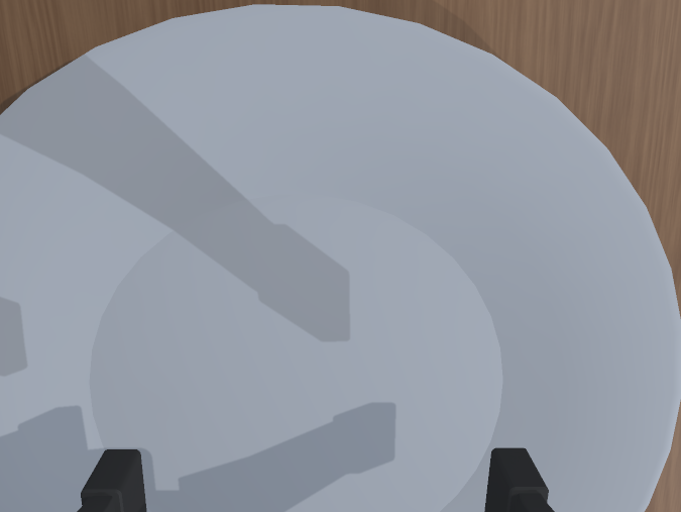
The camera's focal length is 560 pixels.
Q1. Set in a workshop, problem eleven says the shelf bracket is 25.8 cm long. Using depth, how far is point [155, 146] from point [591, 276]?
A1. approx. 13.4 cm

